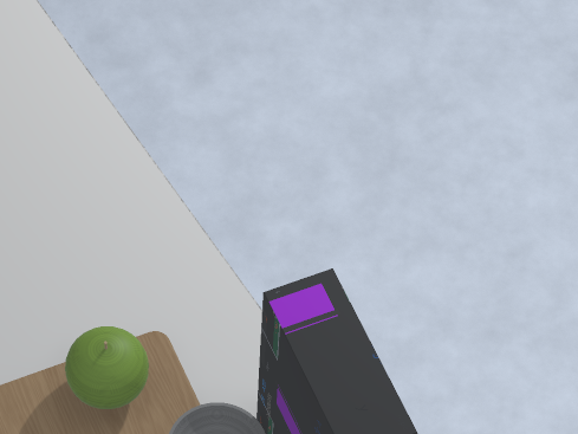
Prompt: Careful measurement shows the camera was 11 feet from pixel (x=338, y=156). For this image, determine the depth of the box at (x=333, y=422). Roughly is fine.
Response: 6 feet

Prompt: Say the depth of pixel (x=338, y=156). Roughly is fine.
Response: 11 feet

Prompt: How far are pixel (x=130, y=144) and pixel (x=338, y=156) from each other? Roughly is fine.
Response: 4 feet

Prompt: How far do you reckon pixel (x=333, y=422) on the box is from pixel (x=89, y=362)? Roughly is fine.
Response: 1 foot

